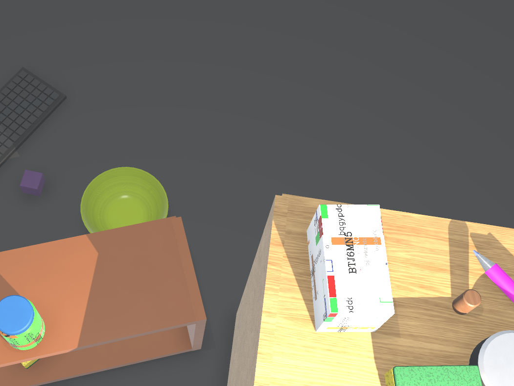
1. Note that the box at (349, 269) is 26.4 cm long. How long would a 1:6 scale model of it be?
4.4 cm
